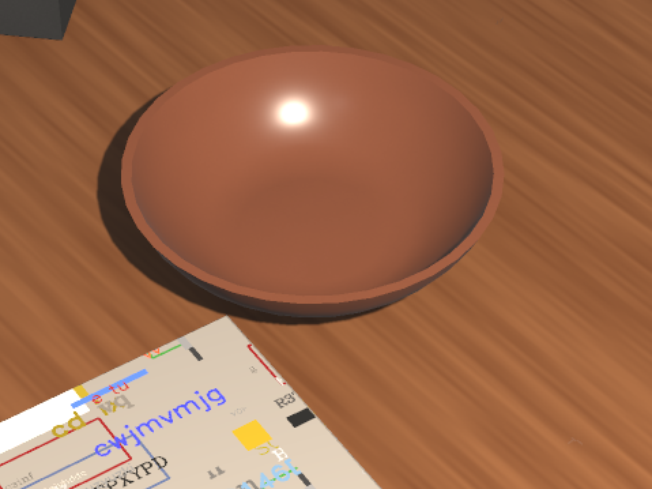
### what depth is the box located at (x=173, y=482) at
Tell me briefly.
Approximately 569 mm.

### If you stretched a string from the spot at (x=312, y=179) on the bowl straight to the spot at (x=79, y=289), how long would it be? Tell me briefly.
roughly 80 mm

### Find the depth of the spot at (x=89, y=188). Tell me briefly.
688 mm from the camera.

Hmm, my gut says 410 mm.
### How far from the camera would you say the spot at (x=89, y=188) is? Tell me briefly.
Depth: 688 mm.

